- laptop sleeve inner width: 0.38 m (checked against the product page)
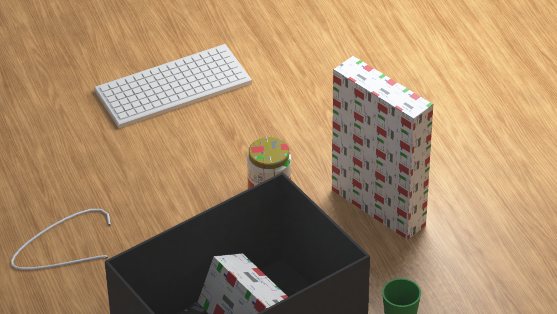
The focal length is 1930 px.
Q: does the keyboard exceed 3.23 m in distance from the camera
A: Yes
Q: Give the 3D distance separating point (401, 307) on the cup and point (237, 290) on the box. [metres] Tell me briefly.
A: Around 0.29 m, point to point.
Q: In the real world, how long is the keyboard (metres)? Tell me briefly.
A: It comes to about 0.3 m.
